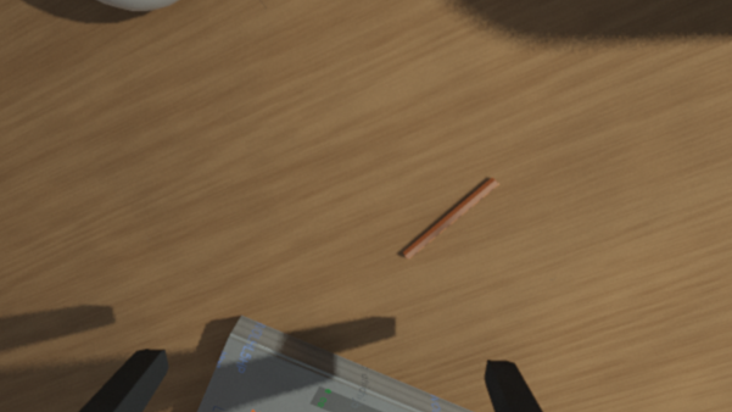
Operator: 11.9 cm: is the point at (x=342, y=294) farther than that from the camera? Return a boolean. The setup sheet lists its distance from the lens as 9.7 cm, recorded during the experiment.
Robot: False.
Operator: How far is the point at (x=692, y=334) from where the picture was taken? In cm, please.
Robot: Seen from the camera, the point at (x=692, y=334) lies at a depth of 9.7 cm.
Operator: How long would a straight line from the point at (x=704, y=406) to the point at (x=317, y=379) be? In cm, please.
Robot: The straight-line distance between the point at (x=704, y=406) and the point at (x=317, y=379) is 10.7 cm.
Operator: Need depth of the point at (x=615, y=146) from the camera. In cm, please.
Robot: Relative to the camera, the point at (x=615, y=146) sits at a depth of 8.4 cm.
